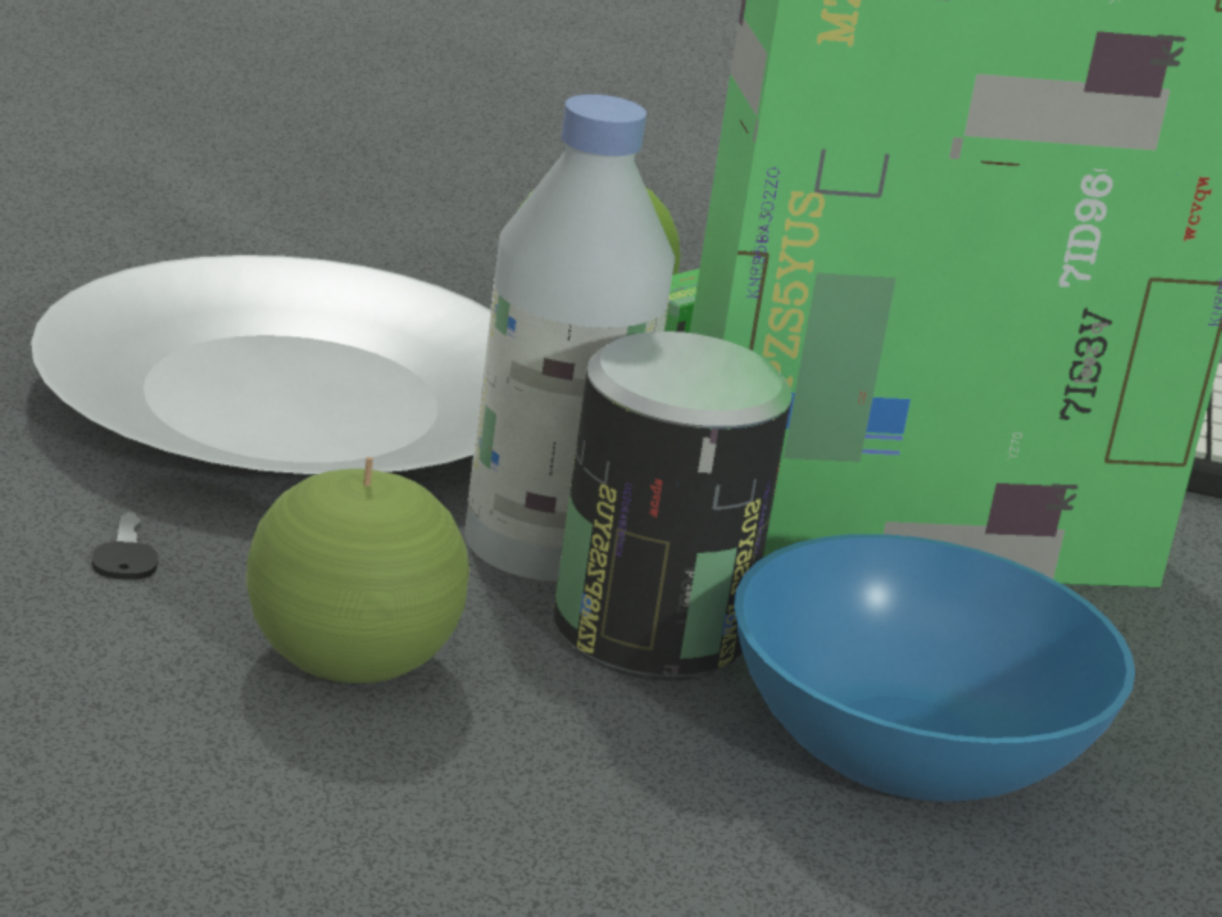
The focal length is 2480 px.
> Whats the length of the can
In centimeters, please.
13 centimeters end to end.
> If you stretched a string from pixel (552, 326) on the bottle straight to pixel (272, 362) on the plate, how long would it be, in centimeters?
Straight line: 22 centimeters.
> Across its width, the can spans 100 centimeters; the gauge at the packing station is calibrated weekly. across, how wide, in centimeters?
Roughly 7 centimeters. The 100 centimeters figure must have the wrong number or unit.
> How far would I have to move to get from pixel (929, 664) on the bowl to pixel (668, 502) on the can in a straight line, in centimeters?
Looks like 13 centimeters.
